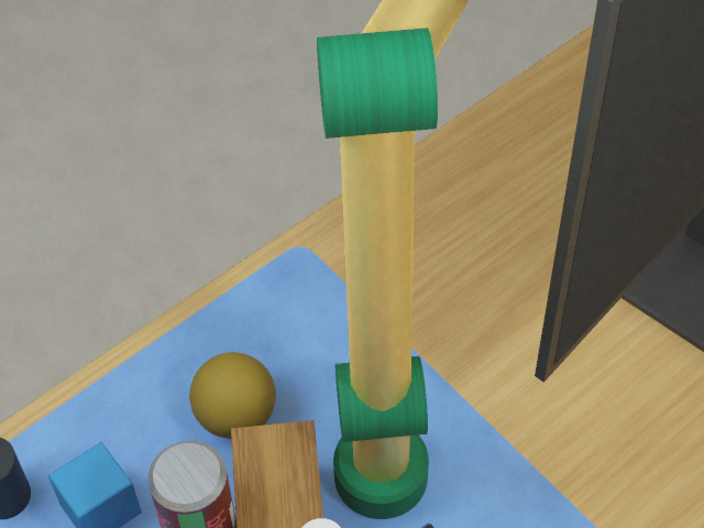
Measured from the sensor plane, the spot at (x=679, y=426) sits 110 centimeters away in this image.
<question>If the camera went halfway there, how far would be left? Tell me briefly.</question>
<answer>That would be 55 centimeters.</answer>
